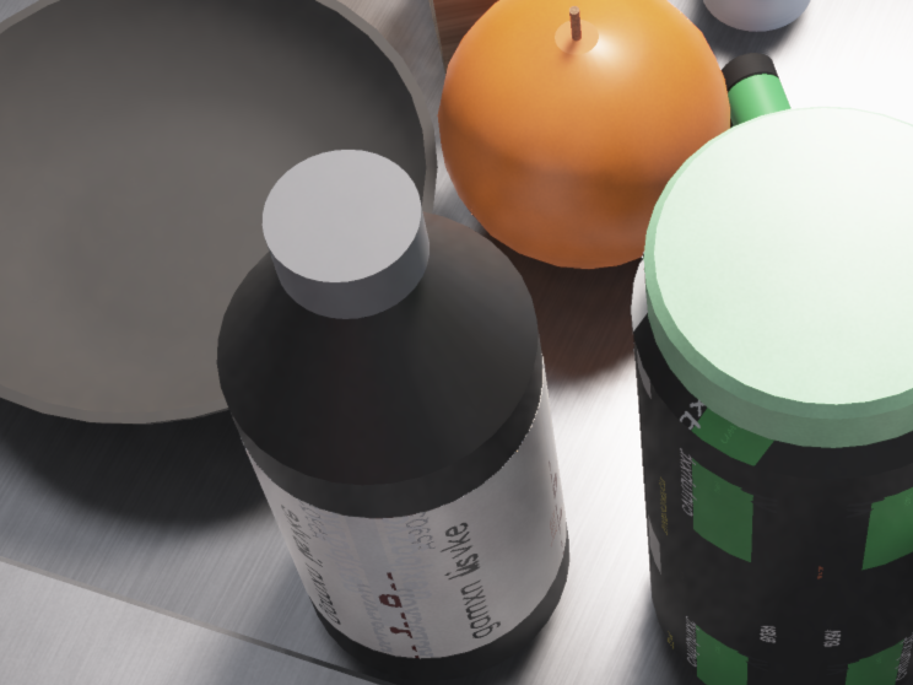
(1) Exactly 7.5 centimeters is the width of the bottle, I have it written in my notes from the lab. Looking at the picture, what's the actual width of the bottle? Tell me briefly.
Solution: 7.5 centimeters
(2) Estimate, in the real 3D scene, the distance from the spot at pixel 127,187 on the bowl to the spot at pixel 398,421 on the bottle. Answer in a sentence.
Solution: I get 23.4 centimeters.
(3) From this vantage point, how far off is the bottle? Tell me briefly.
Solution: 48.1 centimeters.
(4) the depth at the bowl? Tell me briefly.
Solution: 67 centimeters from the camera.
